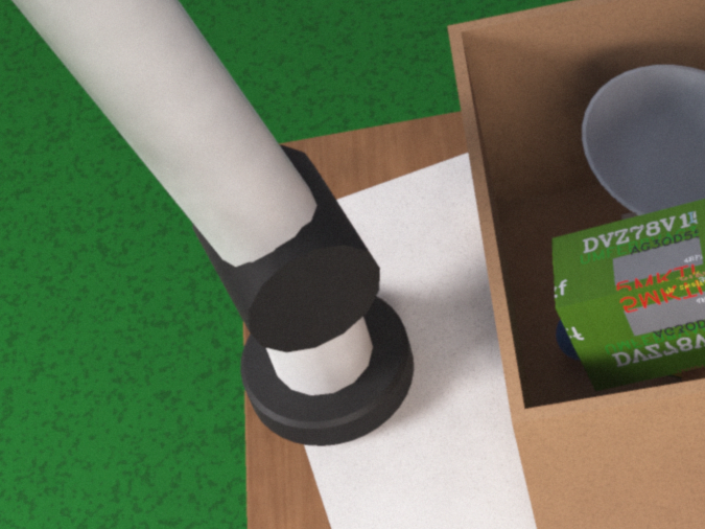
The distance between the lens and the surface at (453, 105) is 2.922 meters.
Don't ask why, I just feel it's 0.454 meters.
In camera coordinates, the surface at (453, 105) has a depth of 2.922 meters.
